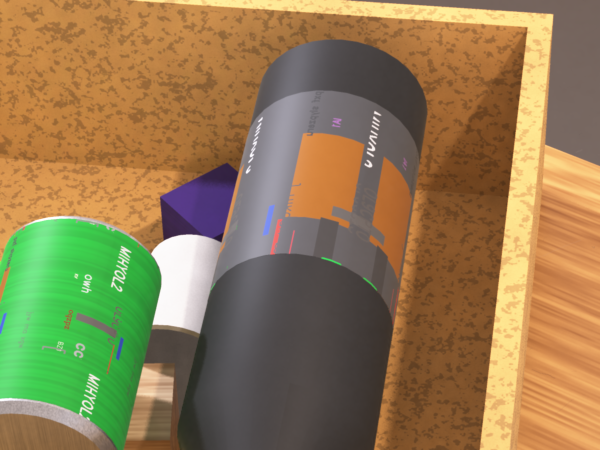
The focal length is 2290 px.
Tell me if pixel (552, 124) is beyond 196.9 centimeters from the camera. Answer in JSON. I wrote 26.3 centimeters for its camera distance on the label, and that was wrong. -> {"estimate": true}
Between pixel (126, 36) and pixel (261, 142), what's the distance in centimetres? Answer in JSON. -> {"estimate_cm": 14.2}
